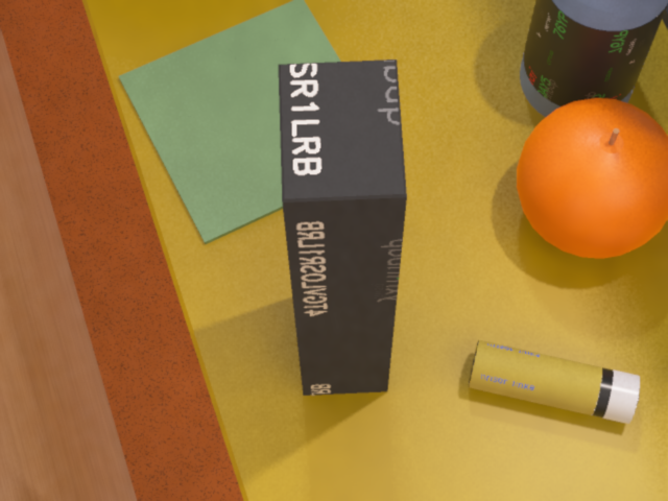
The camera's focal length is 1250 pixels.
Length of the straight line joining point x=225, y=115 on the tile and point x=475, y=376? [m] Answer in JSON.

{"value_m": 0.177}

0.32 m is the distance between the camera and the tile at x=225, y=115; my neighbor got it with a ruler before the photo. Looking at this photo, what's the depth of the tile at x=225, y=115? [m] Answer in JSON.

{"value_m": 0.32}

